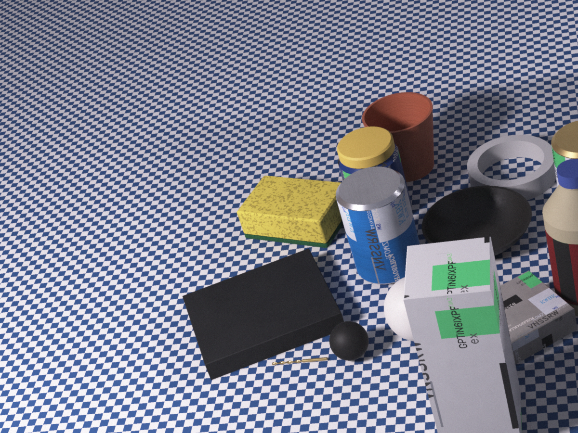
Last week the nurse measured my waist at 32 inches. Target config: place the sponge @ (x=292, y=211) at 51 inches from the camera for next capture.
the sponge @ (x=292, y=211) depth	55 inches
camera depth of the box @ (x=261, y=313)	51 inches
